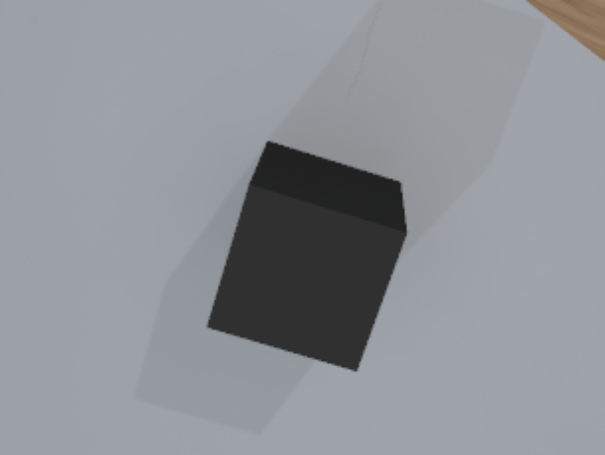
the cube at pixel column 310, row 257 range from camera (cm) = 19
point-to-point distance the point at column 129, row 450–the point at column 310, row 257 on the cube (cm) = 10
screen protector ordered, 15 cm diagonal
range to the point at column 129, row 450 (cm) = 25
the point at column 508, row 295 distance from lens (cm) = 23
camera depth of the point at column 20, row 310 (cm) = 24
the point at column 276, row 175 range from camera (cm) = 20
